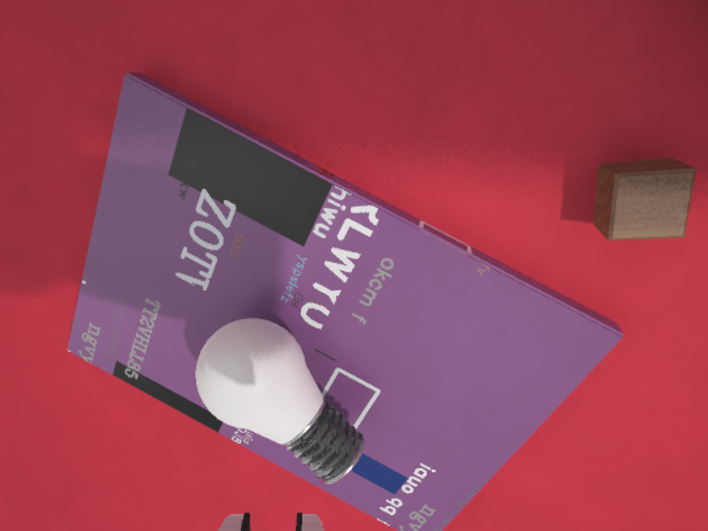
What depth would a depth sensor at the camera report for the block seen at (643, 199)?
Roughly 15.3 cm from the viewpoint.
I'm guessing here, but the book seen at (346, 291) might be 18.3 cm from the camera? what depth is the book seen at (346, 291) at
19.5 cm, roughly.
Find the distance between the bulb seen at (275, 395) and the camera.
The depth is 17.4 cm.
